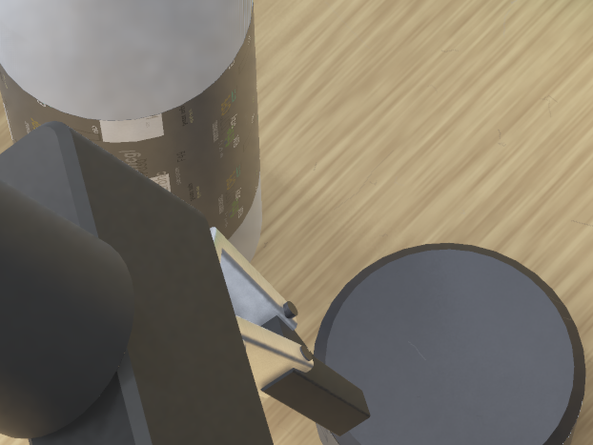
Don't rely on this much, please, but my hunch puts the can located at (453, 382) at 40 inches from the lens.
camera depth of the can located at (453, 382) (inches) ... 31
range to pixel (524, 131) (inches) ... 34
